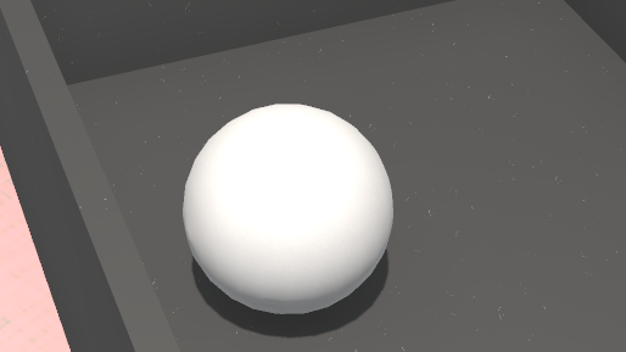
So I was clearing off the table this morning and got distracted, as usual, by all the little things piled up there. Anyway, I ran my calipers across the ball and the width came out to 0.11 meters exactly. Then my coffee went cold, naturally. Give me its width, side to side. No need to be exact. 0.11 meters
